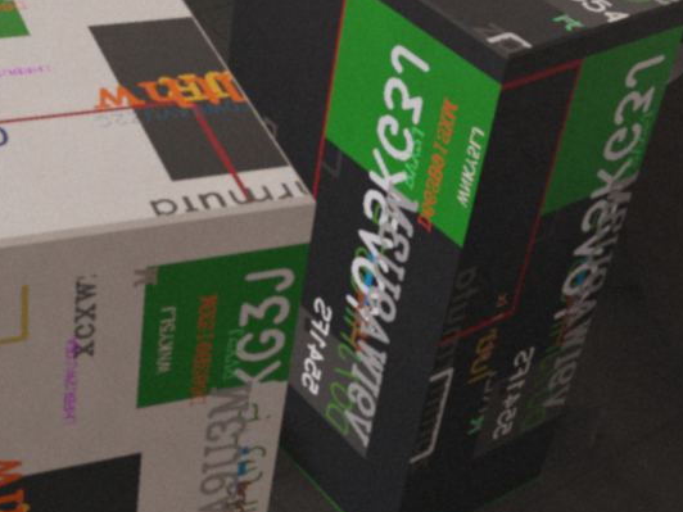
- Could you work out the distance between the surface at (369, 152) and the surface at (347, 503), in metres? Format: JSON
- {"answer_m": 0.11}
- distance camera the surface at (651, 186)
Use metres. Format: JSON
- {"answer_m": 0.44}
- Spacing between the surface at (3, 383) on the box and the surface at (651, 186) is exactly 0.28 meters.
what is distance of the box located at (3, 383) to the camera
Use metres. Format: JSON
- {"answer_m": 0.18}
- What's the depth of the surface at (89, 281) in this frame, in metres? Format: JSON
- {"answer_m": 0.18}
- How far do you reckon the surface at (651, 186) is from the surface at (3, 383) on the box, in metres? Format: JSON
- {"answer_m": 0.28}
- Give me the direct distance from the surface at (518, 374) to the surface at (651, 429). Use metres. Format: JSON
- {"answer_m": 0.09}
